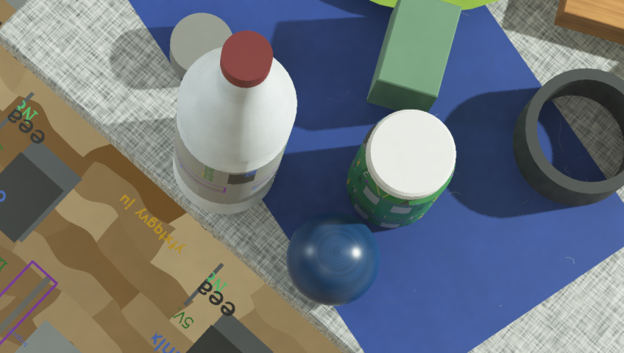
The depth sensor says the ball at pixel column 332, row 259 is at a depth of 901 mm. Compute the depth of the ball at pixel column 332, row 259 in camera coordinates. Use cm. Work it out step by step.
Depth ≈ 90.1 cm, as given
Answer: 90.1 cm
